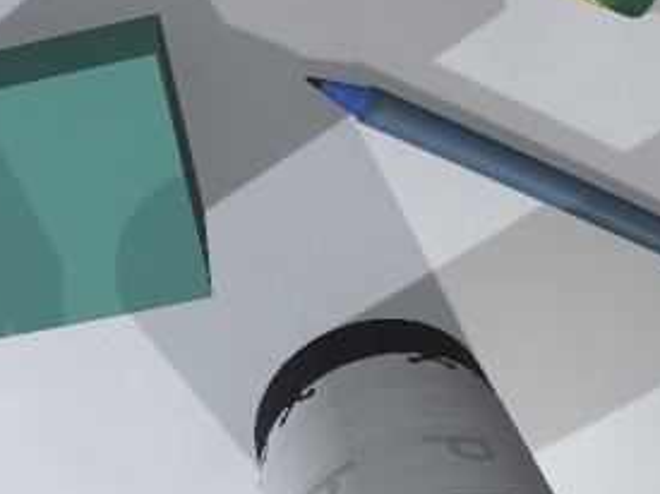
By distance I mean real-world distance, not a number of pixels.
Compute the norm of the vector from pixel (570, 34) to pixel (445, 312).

Roughly 2.3 inches in a straight line.

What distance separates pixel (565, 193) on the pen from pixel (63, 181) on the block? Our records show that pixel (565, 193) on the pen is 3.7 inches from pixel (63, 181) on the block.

I get 3.7 inches.

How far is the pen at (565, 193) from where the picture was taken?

7.4 inches from the camera.

